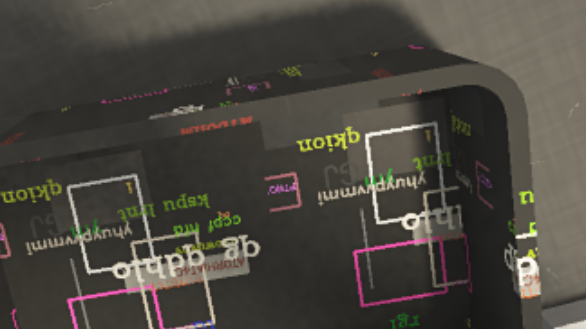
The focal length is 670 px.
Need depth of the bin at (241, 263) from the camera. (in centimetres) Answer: approx. 32.2 centimetres
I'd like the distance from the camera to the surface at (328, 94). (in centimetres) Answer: approx. 24.1 centimetres
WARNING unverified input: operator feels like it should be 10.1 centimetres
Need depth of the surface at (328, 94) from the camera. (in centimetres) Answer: approx. 24.1 centimetres
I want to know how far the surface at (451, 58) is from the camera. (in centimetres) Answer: approx. 25.9 centimetres
